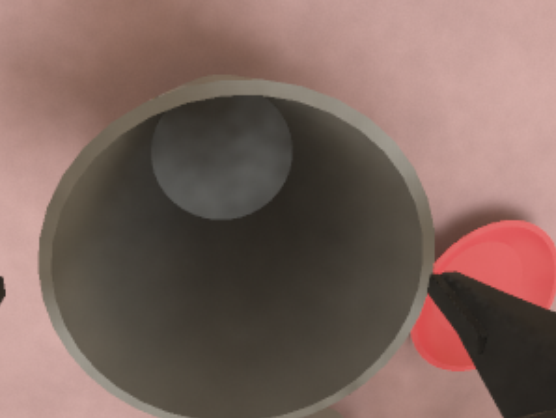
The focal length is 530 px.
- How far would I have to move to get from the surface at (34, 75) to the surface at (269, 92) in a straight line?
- 0.132 metres
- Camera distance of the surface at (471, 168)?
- 0.231 metres
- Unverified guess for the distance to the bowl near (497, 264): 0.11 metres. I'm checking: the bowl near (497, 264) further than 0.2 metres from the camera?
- yes
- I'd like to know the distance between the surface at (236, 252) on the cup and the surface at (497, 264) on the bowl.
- 0.133 metres
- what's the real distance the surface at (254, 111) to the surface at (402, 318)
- 0.107 metres
